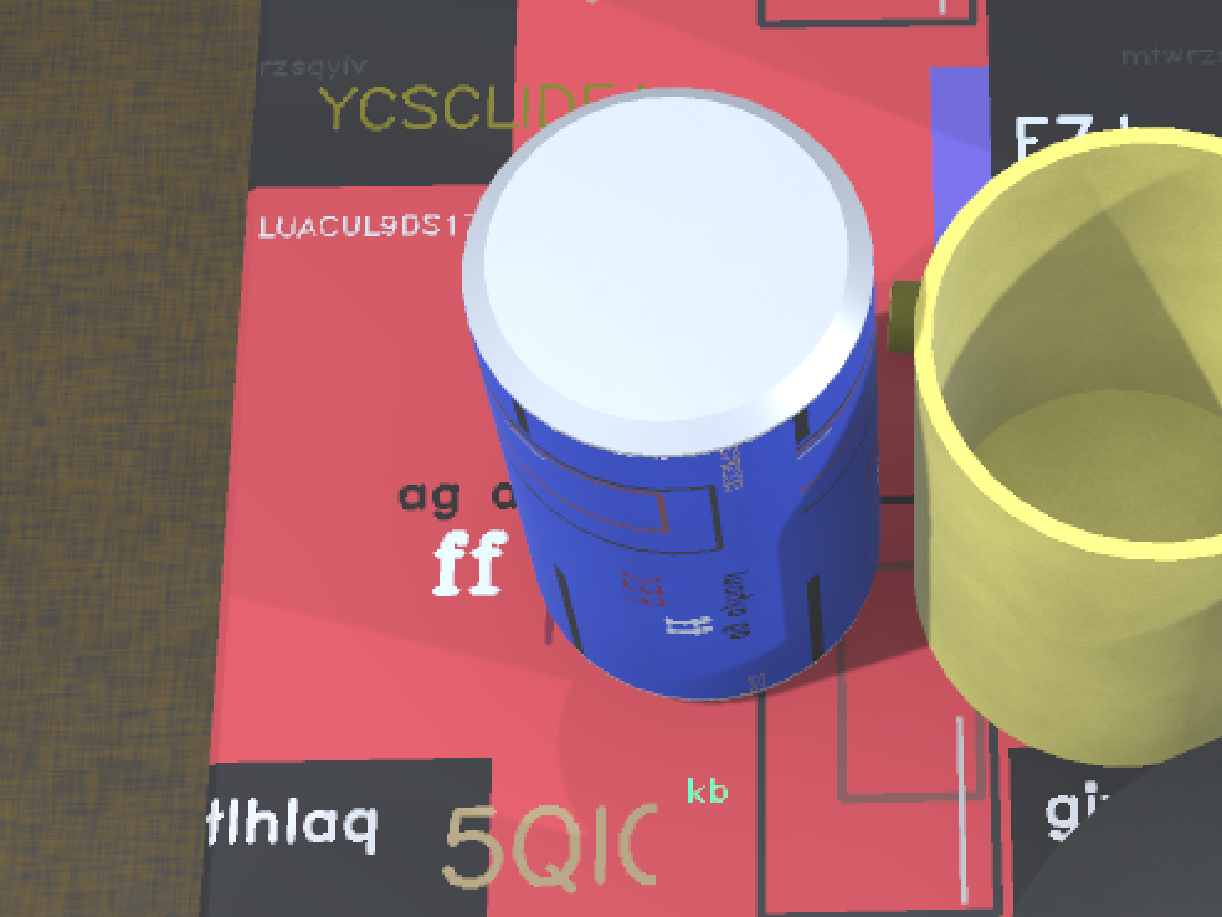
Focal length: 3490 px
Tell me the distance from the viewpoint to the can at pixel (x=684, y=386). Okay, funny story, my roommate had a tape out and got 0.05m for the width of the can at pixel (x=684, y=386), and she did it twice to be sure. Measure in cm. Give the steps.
True size ≈ 5.0 cm (as stated)
Opposite edges: (489, 402), (874, 386)
Apparent size = sqrt((874 - 489)^2 + (402 - 386)^2) = 385 px
Depth = focal length * true size / apparent size = 3490 * 5.0 / 385 = 45.3 cm
